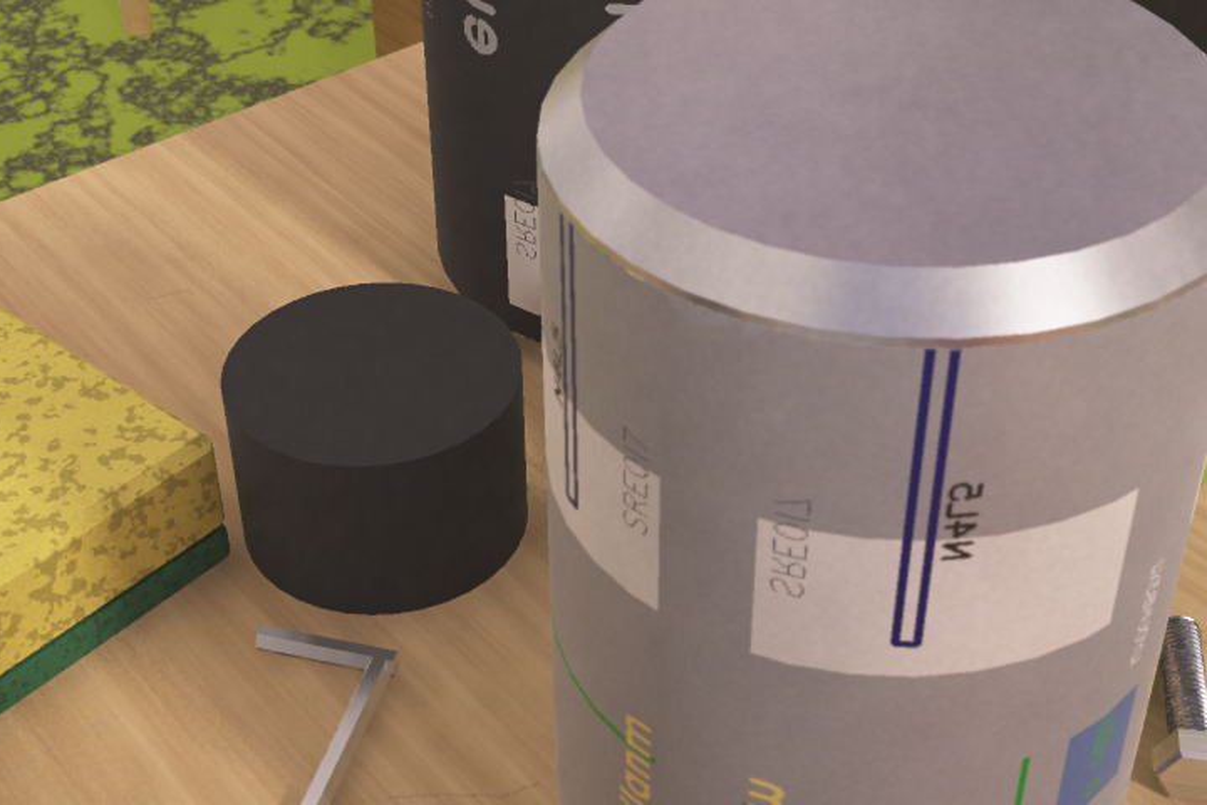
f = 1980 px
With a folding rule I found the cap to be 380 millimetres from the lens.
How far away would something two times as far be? That would be 760 millimetres.
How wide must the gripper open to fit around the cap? 58 millimetres
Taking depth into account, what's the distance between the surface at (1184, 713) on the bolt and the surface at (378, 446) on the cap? 157 millimetres
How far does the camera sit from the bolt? Depth: 359 millimetres.
